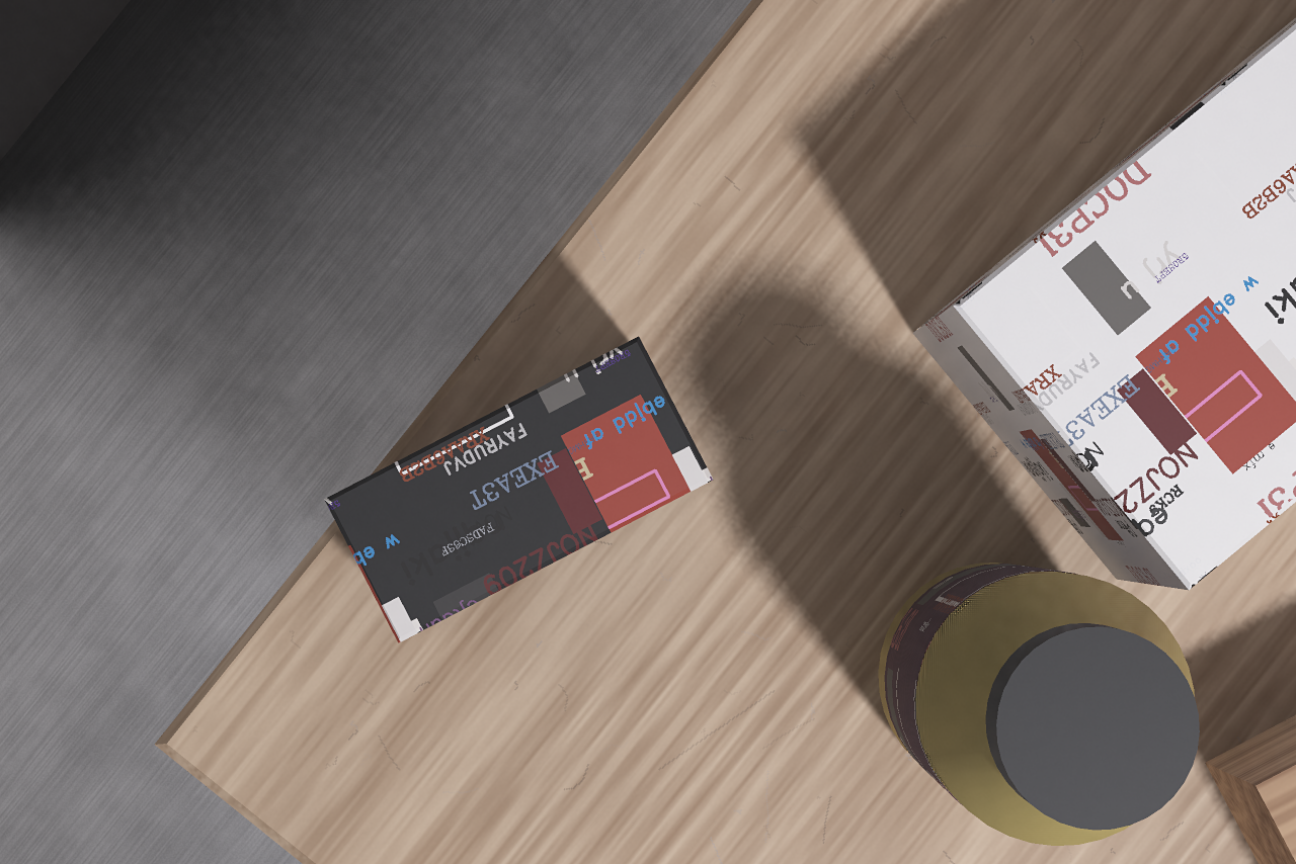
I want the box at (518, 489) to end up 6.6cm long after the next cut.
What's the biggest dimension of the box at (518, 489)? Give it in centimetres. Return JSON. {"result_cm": 6.1}
